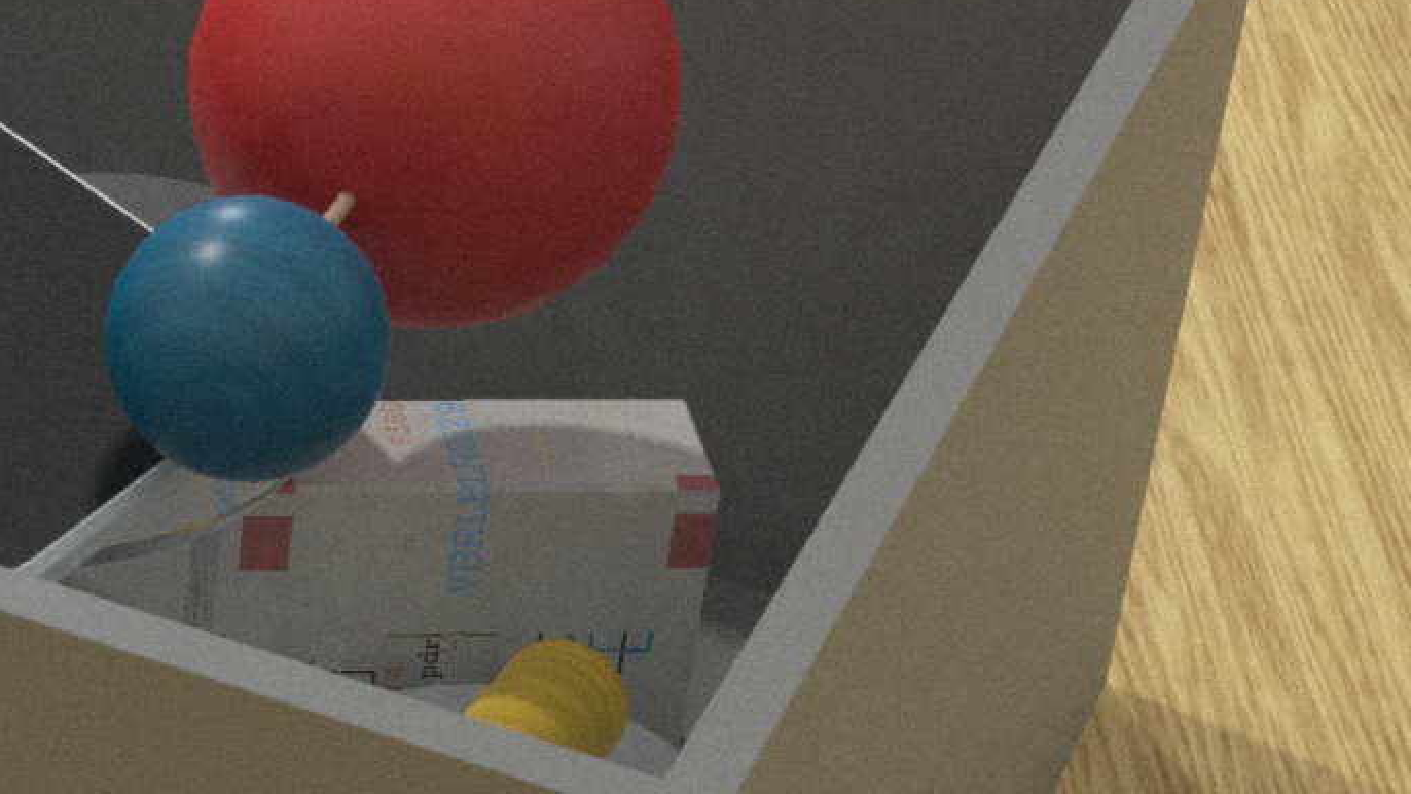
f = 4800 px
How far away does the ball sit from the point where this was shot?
69.4 centimetres
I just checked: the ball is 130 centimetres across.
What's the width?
That 130 centimetres doesn't fit this picture. I'd estimate 4.2 centimetres.
